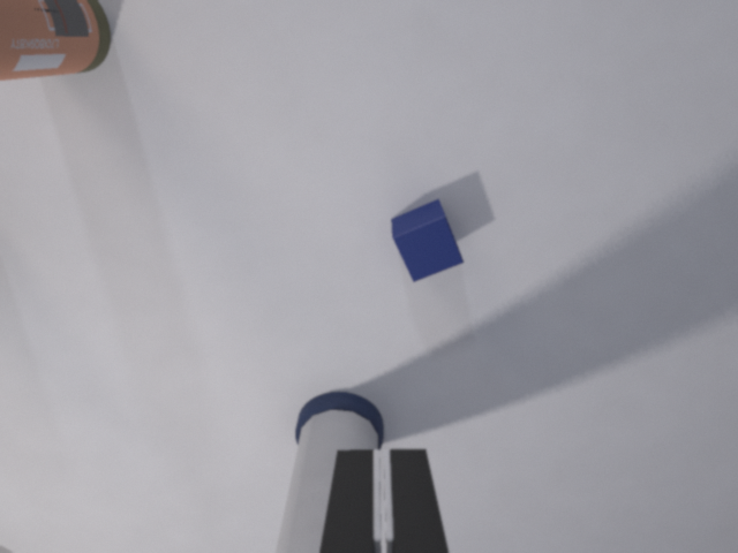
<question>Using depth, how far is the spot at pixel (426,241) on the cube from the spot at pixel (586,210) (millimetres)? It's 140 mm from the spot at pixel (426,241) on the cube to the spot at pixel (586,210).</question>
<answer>140 mm.</answer>
